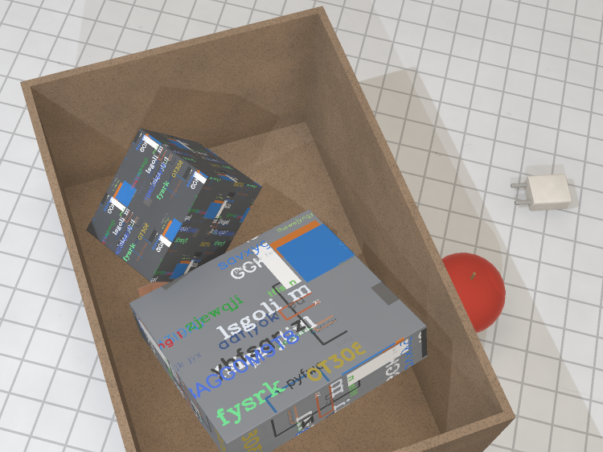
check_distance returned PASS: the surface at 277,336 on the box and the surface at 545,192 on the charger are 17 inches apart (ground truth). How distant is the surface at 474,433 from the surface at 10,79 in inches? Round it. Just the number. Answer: 28
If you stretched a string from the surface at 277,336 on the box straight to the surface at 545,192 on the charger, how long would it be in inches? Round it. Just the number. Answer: 17
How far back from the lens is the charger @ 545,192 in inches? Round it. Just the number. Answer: 43
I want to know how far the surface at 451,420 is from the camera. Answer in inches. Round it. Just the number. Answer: 37
